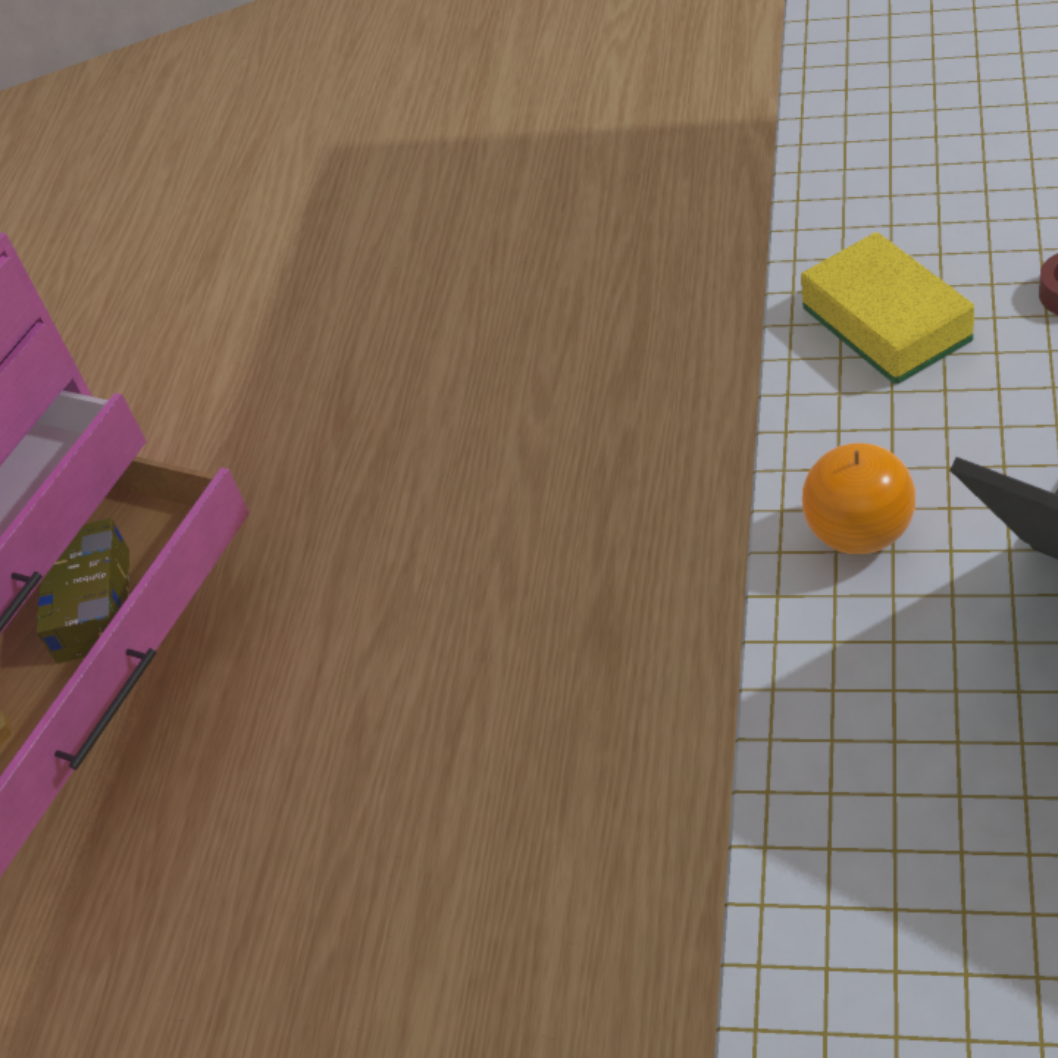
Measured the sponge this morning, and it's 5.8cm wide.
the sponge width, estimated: 5.8cm
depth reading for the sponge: 83cm
